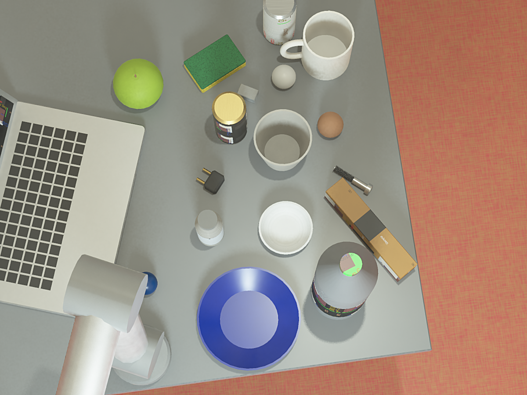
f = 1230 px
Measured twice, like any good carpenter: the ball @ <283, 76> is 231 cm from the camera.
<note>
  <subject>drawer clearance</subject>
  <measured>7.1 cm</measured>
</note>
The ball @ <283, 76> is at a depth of 231 cm.
